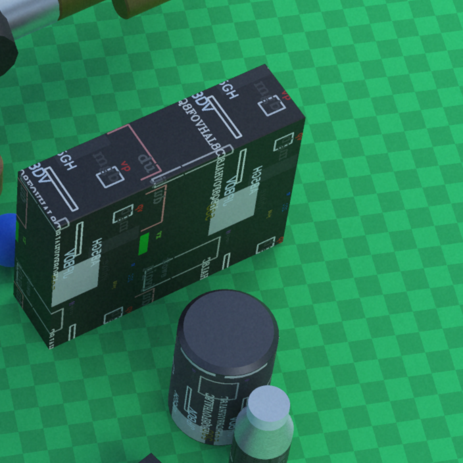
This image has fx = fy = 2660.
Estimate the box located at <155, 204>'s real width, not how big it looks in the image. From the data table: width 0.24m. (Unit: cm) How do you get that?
True size = 24.0 cm (from the question)
So the width is 24.0 cm.
